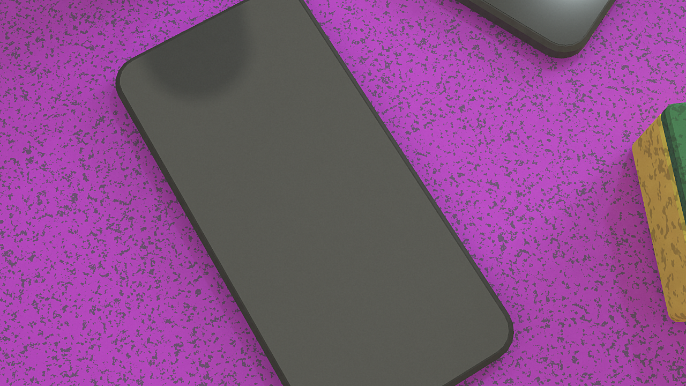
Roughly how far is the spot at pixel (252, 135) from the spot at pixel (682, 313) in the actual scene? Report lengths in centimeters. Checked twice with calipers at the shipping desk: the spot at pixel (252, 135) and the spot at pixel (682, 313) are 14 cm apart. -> 14 centimetres.
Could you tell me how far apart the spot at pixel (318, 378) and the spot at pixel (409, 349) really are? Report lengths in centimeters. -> Approximately 2.8 centimetres.
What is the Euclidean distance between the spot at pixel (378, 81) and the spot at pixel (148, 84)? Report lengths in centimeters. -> Approximately 7.5 centimetres.
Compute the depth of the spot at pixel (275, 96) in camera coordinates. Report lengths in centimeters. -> Approximately 28.7 centimetres.
